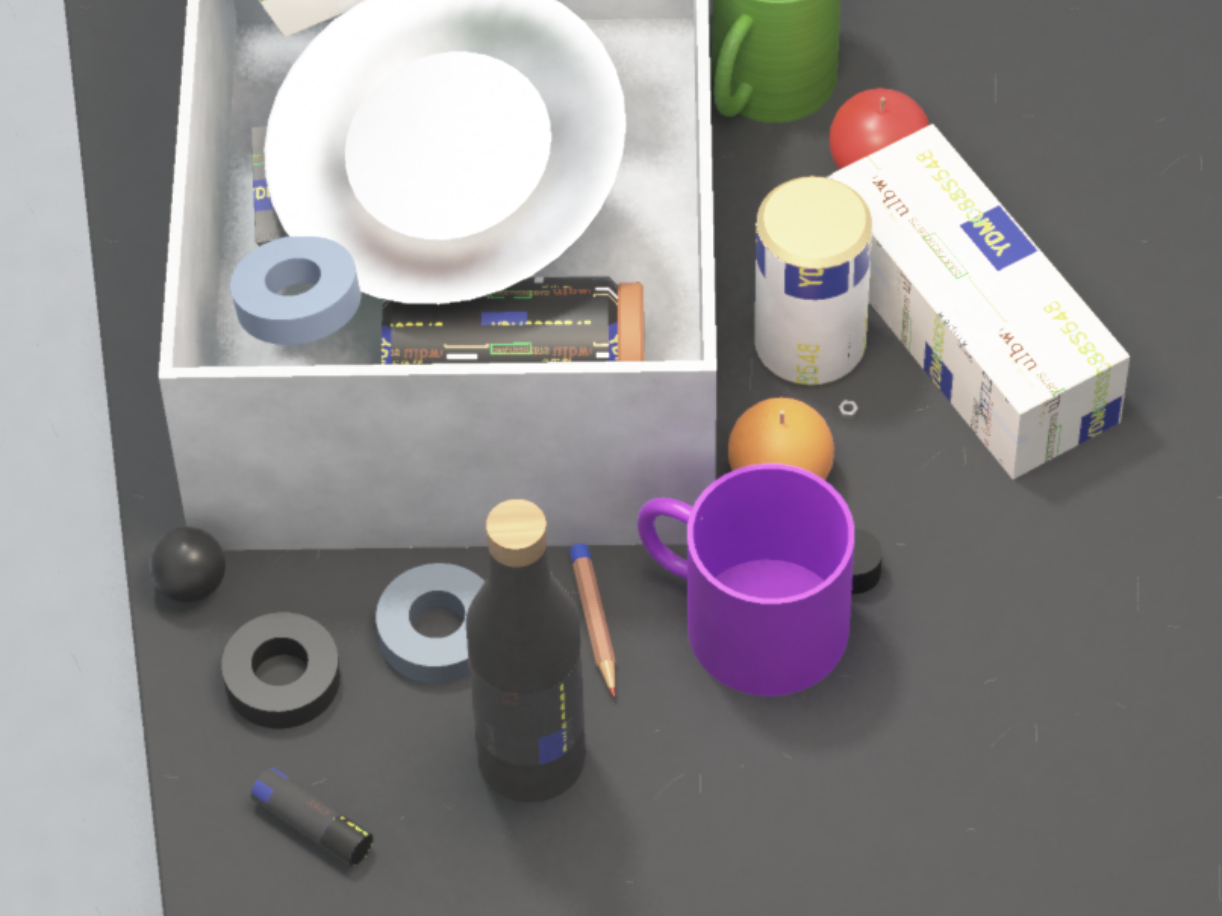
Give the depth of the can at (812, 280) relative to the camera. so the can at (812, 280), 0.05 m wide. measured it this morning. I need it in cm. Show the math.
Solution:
Actual size = 5.0 cm (given)
Opposite edges: (755, 279), (867, 281)
Apparent size = √((867 − 755)² + (281 − 279)²) = 112 px
Focal length ≈ 4040 px
Depth = focal length × actual size / apparent size = 4040 × 5.0 / 112 = 180.4 cm
